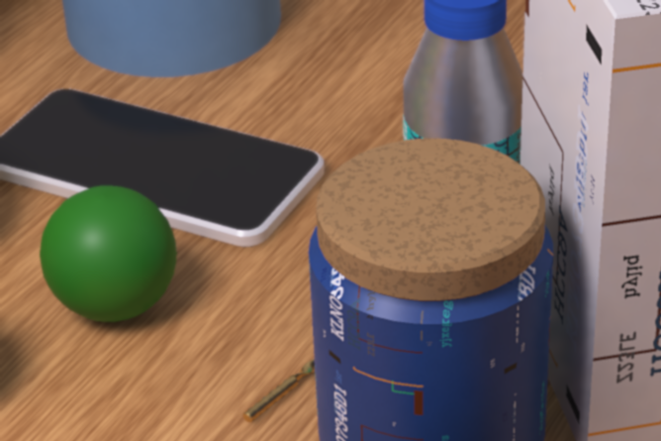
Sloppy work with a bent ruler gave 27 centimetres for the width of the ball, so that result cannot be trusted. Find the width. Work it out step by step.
Distance ≈ 71.2 cm
Opposite edges: (48, 223), (168, 283)
Apparent span = √((168 - 48)² + (283 - 223)²) = 134 px
Focal length ≈ 1860 px
True span = distance · apparent span / focal length = 71.2 · 134 / 1860 = 5.1 cm
